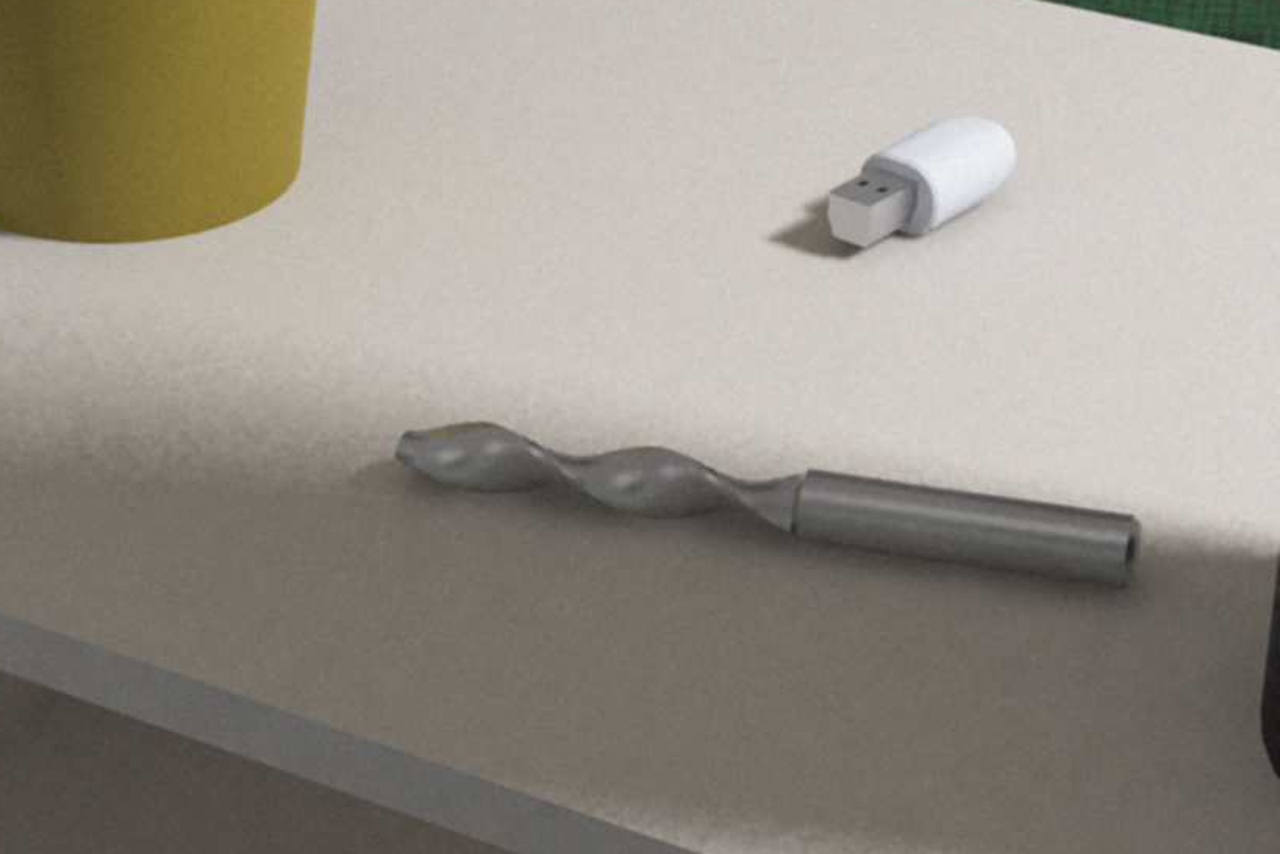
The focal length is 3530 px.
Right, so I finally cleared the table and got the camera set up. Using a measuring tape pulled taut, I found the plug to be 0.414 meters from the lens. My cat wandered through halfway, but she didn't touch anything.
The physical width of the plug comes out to 0.011 meters.
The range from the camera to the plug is 0.414 meters.
